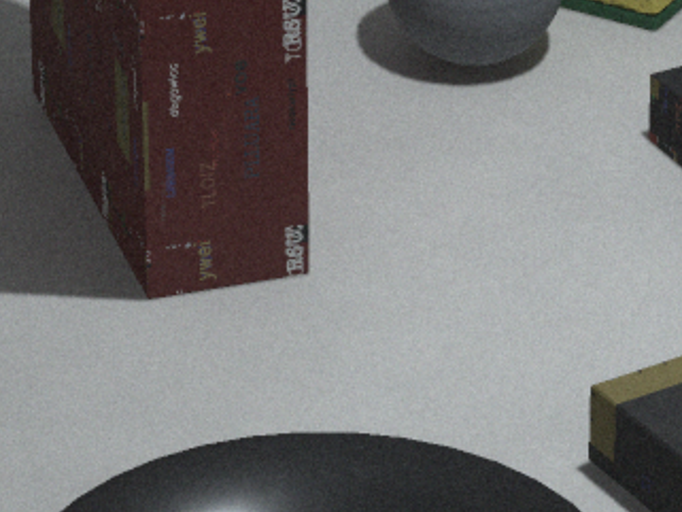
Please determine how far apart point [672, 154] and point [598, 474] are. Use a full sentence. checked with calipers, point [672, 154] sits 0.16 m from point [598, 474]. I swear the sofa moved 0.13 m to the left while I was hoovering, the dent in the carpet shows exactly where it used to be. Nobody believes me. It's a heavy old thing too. A straight line from point [672, 154] to point [598, 474] would be 0.16 m long.
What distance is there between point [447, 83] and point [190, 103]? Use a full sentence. Measured point to point, point [447, 83] and point [190, 103] are 0.14 m apart.
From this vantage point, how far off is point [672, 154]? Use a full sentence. The camera sees point [672, 154] at a depth of 1.32 m.
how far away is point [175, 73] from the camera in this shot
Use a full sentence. The distance between the lens and point [175, 73] is 1.23 m.
